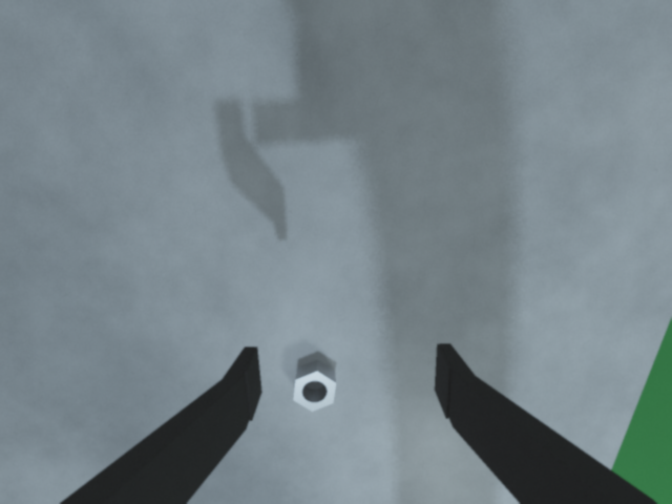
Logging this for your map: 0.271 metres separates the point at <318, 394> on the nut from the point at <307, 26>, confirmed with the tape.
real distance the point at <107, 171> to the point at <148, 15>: 0.104 metres
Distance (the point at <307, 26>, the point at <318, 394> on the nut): 0.271 metres
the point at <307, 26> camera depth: 0.222 metres
